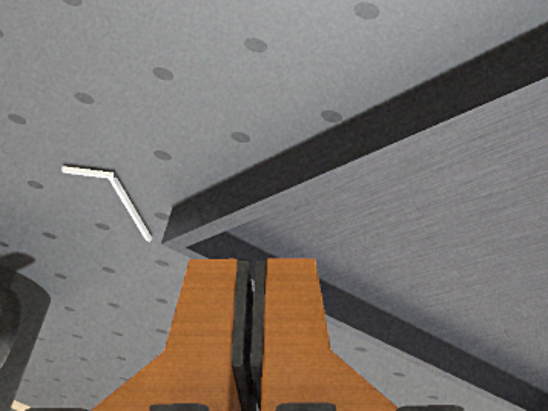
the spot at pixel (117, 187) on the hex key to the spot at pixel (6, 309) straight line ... 126 mm
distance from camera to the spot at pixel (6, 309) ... 437 mm
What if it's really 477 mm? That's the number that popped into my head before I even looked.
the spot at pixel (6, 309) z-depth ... 437 mm
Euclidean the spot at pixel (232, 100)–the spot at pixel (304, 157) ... 31 mm
